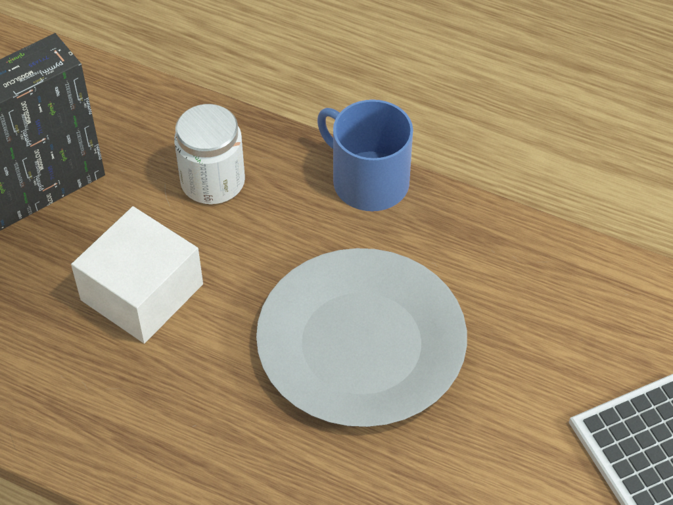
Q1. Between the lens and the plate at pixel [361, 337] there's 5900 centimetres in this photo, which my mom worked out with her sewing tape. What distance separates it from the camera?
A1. About 149 centimetres, going by the photo. Is 5900 centimetres a typo?

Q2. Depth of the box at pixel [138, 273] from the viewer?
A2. approx. 146 centimetres

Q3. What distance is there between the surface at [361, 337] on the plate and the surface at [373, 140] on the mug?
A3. approx. 26 centimetres

